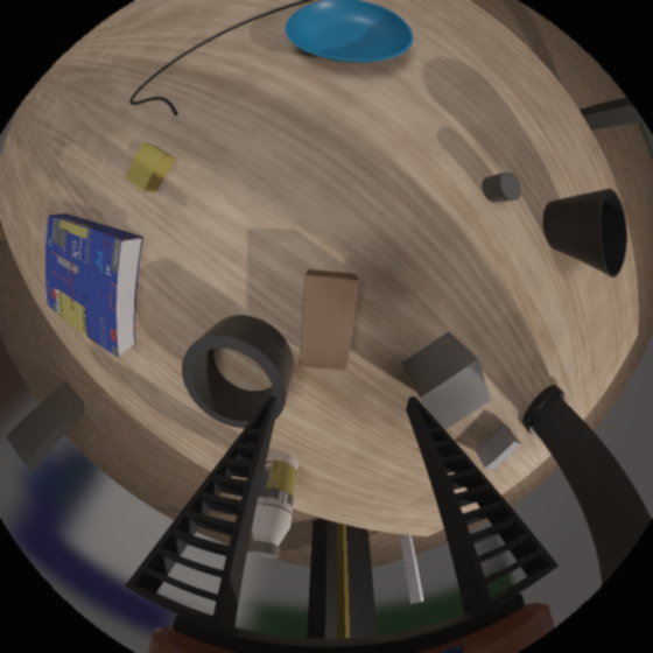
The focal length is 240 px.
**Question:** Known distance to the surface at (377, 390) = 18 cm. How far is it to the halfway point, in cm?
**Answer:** 9

